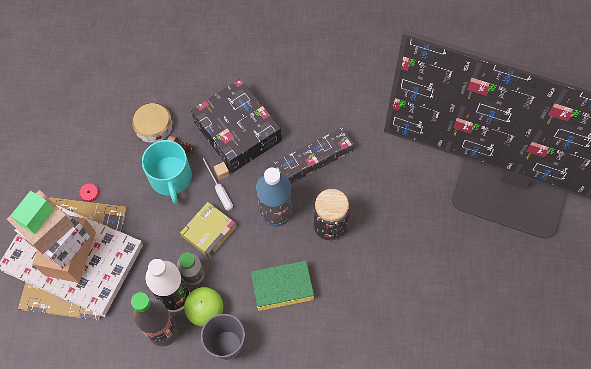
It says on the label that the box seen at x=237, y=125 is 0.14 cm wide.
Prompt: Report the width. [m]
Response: That 0.14 cm doesn't fit this picture. I'd estimate 0.14 m.

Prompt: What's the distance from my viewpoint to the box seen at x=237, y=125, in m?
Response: About 1.64 m.

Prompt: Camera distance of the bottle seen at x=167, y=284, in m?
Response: About 1.4 m.

